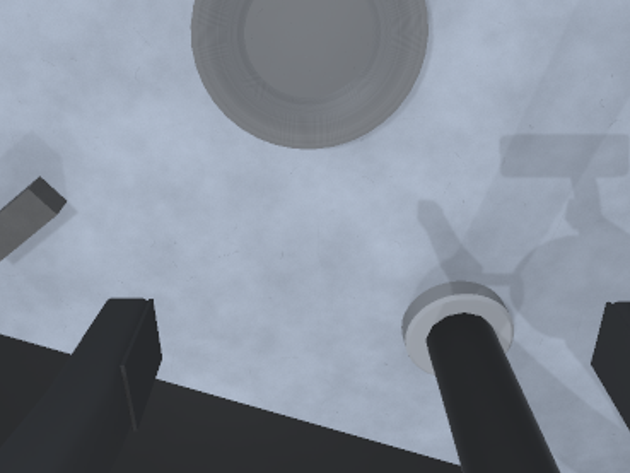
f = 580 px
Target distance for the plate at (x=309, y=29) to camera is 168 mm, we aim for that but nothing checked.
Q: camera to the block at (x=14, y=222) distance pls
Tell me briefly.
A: The depth is 420 mm.
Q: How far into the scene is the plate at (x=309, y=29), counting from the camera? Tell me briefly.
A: Roughly 372 mm.
